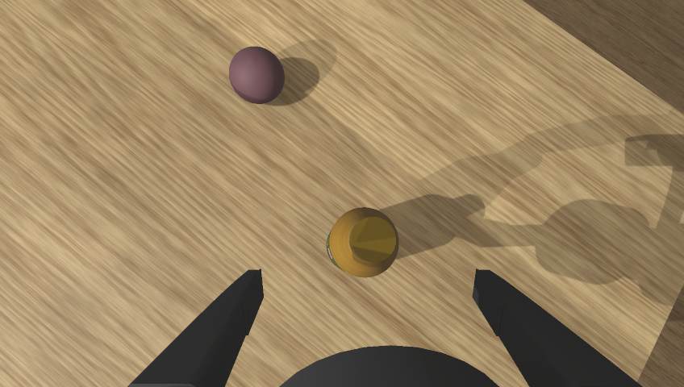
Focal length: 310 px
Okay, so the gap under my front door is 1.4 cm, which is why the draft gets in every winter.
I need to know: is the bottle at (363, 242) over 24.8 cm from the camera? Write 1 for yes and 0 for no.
0
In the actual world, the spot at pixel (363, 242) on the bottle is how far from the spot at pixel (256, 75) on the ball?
~20.1 cm
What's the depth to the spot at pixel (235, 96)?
~35.4 cm
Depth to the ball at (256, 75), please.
~30.4 cm
